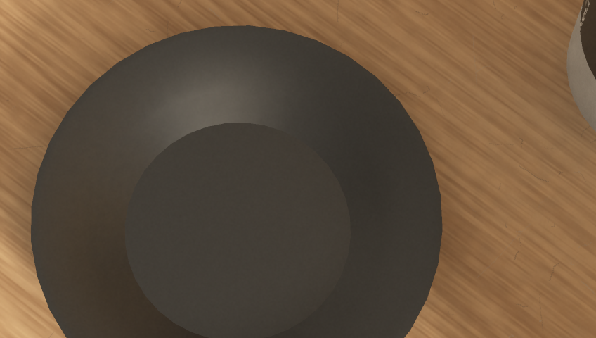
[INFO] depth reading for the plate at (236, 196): 0.786 meters
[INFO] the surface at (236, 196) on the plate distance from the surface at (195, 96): 0.041 meters
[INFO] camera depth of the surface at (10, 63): 0.805 meters
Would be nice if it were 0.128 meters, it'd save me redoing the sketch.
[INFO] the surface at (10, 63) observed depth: 0.805 meters
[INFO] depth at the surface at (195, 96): 0.791 meters
